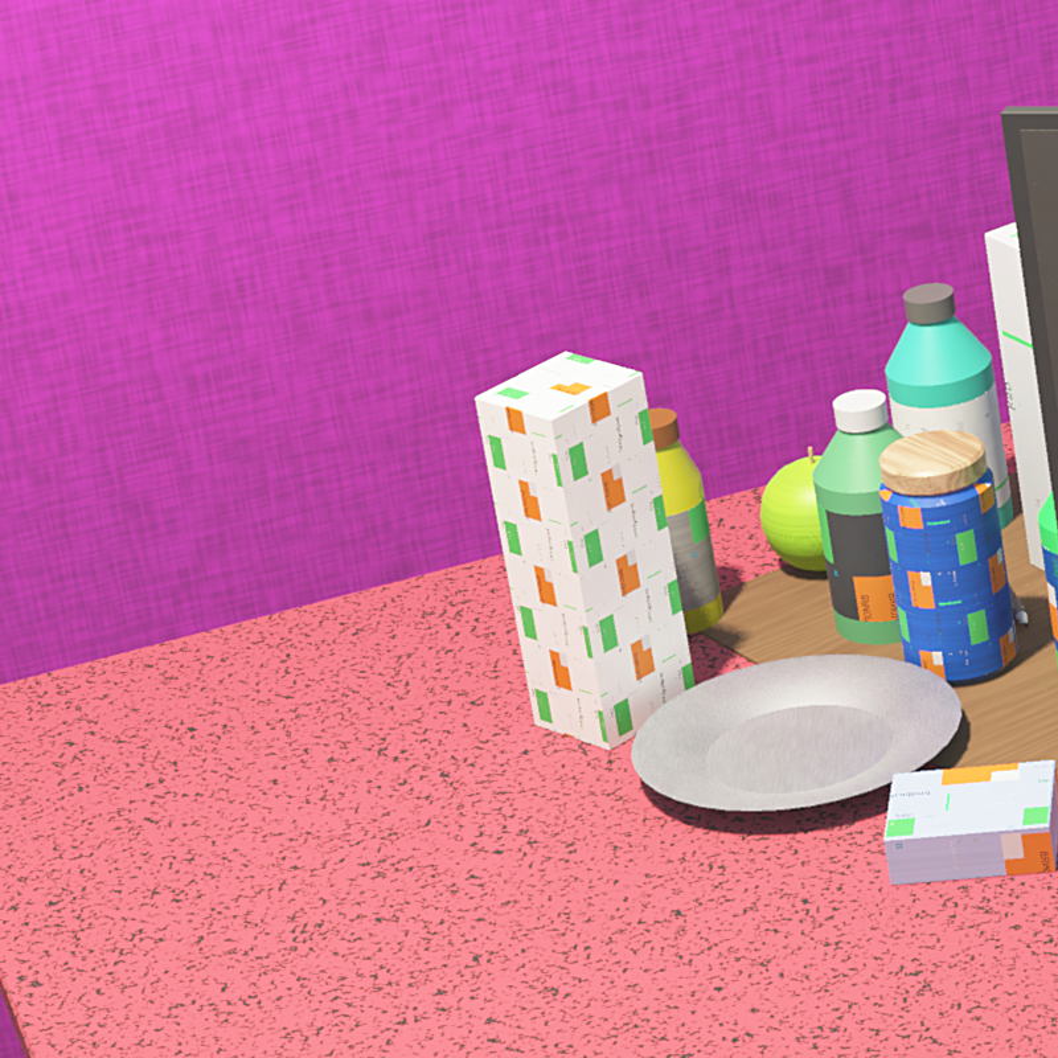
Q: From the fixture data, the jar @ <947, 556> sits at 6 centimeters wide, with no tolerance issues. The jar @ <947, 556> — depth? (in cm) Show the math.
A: Physical size = 6.0 cm (your figure)
Endpoints: (891, 565), (1003, 549)
Size in the image = sqrt((1003 - 891)^2 + (565 - 549)^2) = 113 px
Focal length: about 5410 px
Depth = focal length * physical size / size in the image = 5410 * 6.0 / 113 = 287.3 cm
